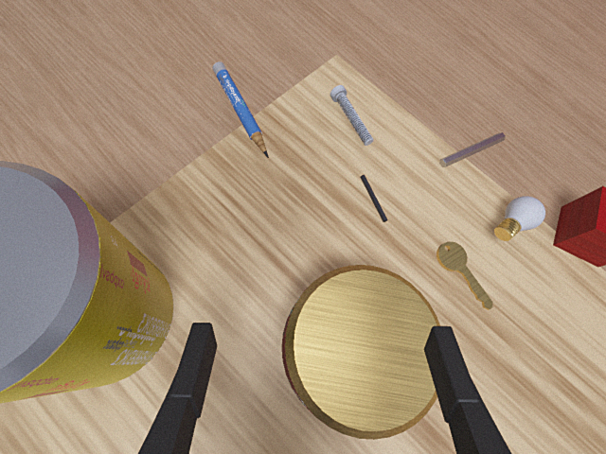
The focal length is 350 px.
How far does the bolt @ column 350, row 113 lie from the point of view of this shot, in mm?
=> 260
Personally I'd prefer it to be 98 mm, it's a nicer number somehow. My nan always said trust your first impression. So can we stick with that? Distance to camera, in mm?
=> 260
